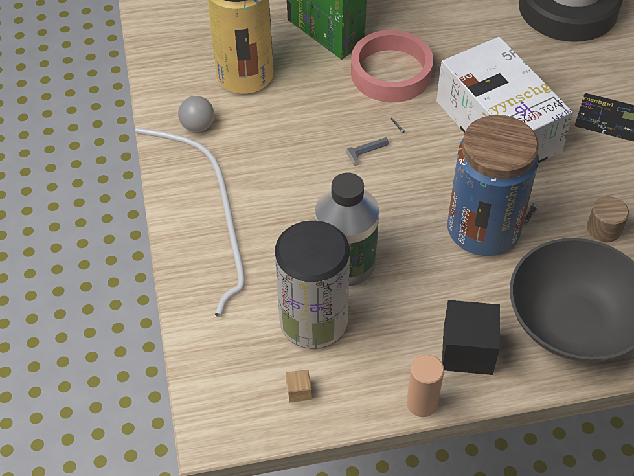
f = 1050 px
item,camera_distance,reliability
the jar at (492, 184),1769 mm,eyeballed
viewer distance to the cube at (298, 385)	954 mm.
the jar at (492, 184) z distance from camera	968 mm.
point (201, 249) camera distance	1072 mm.
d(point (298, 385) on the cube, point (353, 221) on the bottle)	158 mm.
